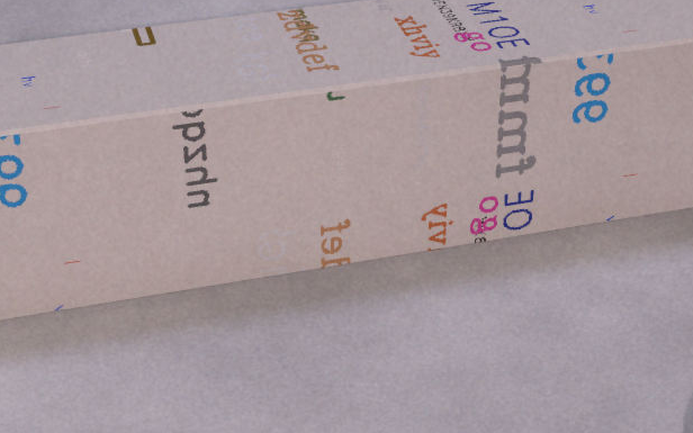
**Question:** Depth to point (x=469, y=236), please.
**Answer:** roughly 32.5 centimetres

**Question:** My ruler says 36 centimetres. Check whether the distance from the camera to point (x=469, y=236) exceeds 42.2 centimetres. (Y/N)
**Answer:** N

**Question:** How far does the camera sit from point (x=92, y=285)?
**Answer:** roughly 33.8 centimetres

